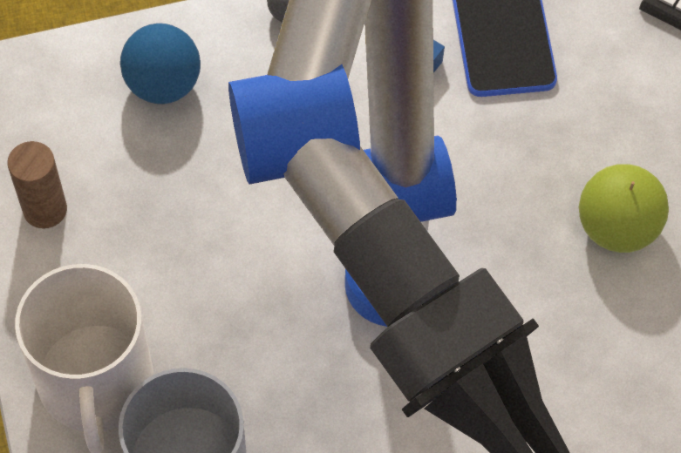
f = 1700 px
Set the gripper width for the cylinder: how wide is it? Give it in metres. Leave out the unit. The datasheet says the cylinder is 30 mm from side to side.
0.03
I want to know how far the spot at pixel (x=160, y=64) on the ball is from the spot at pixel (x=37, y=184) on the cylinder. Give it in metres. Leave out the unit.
0.12
